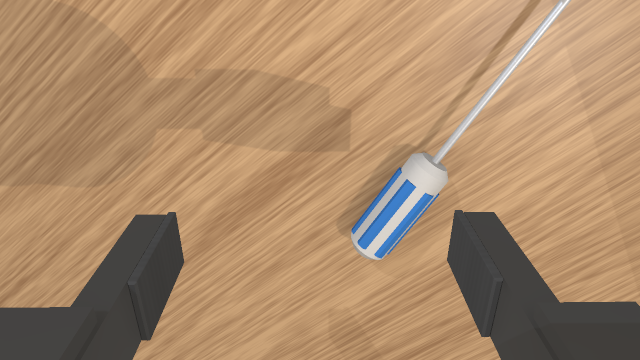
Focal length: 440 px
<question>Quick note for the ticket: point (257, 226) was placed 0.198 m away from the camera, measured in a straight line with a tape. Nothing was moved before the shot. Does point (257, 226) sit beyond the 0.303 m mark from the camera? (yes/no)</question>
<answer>no</answer>
